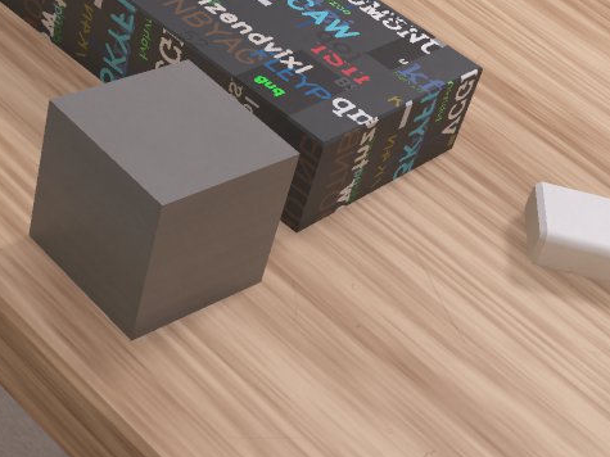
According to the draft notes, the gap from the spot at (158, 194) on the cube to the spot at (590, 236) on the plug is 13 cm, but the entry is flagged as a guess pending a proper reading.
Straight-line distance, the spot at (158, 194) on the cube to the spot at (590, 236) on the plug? 15.9 cm.
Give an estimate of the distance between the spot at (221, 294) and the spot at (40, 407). 5.9 cm.
